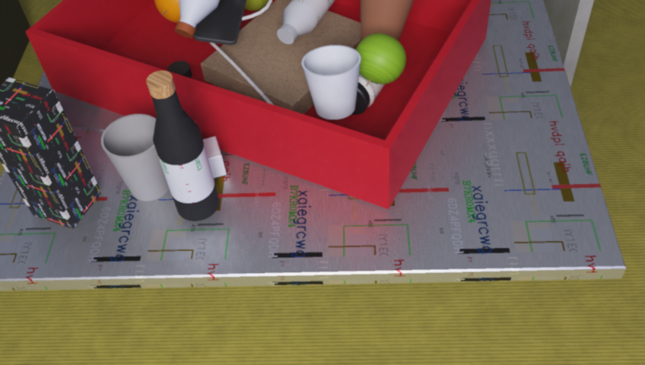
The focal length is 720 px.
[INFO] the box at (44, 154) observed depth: 89 cm
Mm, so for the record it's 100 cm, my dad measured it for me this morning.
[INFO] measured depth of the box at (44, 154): 100 cm
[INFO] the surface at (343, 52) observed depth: 114 cm
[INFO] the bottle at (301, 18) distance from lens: 126 cm
